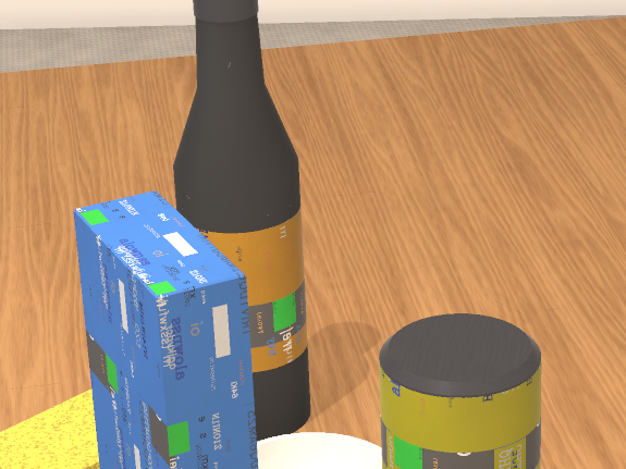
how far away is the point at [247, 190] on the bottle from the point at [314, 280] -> 8.8 in
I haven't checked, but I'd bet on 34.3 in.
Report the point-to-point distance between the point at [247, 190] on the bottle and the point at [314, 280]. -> 8.8 in
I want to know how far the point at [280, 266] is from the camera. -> 37.6 in
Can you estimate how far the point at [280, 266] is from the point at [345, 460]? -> 3.9 in
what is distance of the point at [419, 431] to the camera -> 31.6 in
